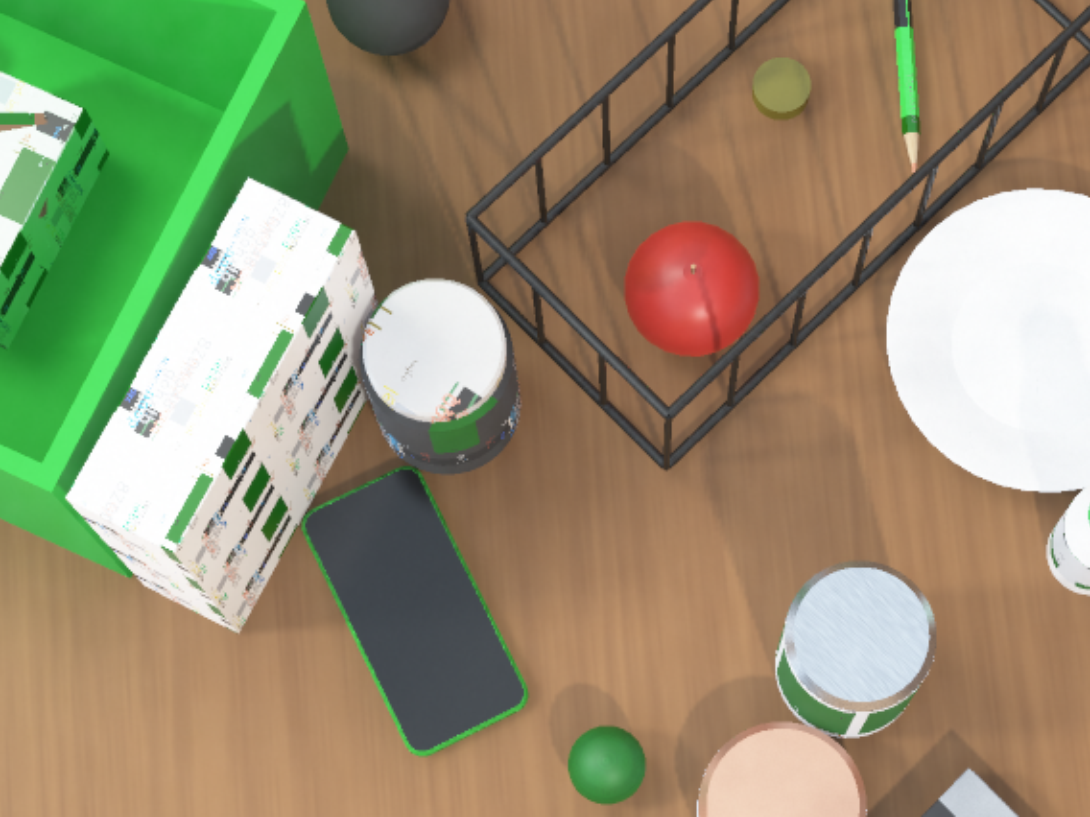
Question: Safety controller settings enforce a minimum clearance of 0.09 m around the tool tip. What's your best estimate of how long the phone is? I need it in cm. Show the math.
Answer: Depth ≈ 156.0 cm
Endpoints: (354, 490), (474, 731)
Size in the image = sqrt((474 - 354)^2 + (731 - 490)^2) = 269 px
Focal length ≈ 3010 px
Actual size = depth * size in the image / focal length = 156.0 * 269 / 3010 = 13.9 cm
